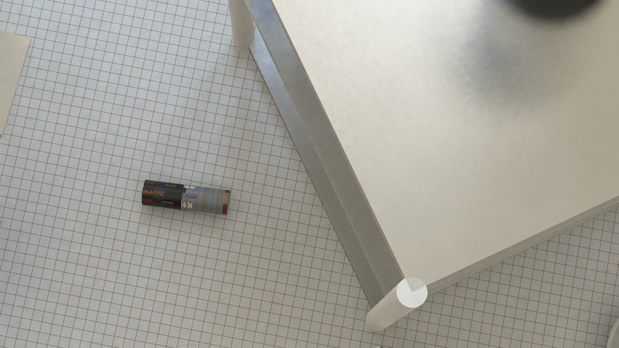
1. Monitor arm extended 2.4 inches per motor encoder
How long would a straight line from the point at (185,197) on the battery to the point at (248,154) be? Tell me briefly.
That's roughly 2.6 inches.
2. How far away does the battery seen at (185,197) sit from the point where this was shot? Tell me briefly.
Roughly 39.9 inches from the viewpoint.
